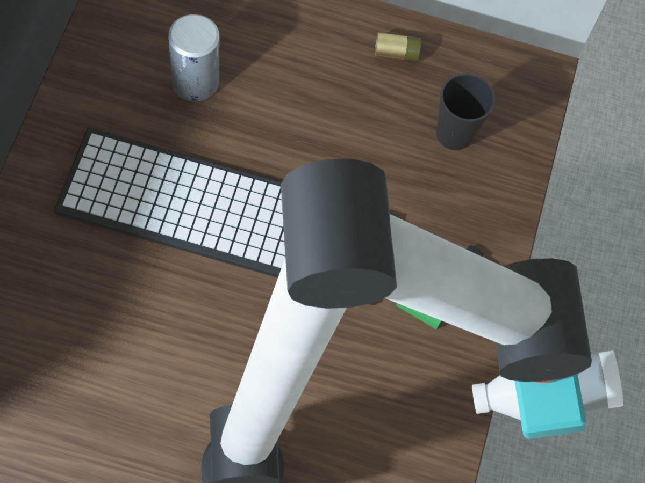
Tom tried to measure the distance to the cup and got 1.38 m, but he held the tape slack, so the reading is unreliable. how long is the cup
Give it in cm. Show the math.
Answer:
Distance ≈ 166.7 cm
Edge pixels: (438, 140), (481, 77)
Apparent size = sqrt((481 - 438)^2 + (140 - 77)^2) = 76 px
Focal length ≈ 1240 px
True size = distance * apparent size / focal length = 166.7 * 76 / 1240 = 10.2 cm
